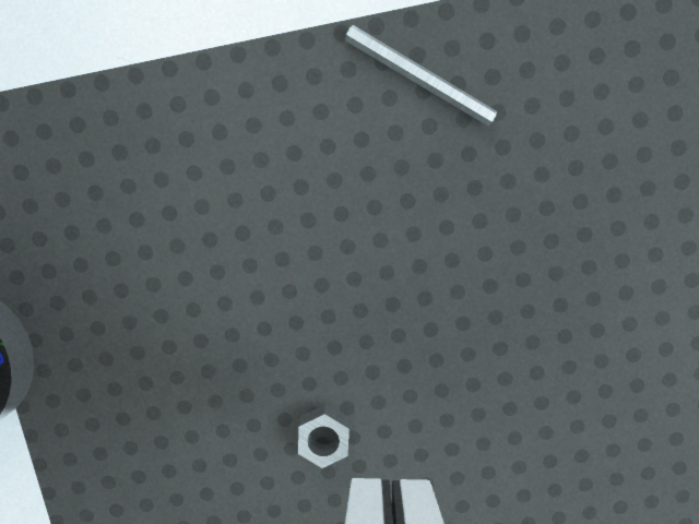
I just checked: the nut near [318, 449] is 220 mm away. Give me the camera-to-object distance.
220 mm.
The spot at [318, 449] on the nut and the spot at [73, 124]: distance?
Approximately 156 mm.
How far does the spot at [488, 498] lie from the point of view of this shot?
Approximately 229 mm.
